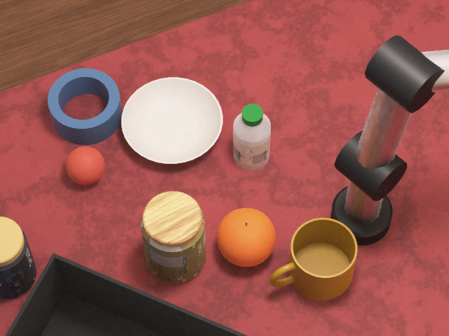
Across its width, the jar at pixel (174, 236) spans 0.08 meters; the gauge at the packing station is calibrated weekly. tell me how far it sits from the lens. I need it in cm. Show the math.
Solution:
Real size ≈ 8.0 cm (your figure)
Opposite edges: (143, 238), (205, 235)
Size in the image = √((205 − 143)² + (238 − 235)²) = 62 px
Focal length ≈ 1260 px
Depth = focal length × real size / size in the image = 1260 × 8.0 / 62 = 162.6 cm
